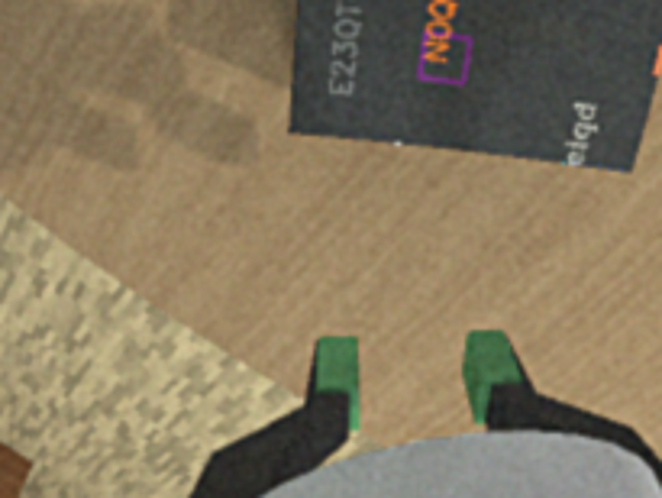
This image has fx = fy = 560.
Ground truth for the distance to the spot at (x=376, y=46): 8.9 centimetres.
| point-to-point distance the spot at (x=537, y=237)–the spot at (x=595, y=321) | 3.8 centimetres |
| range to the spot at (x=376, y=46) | 8.9 centimetres |
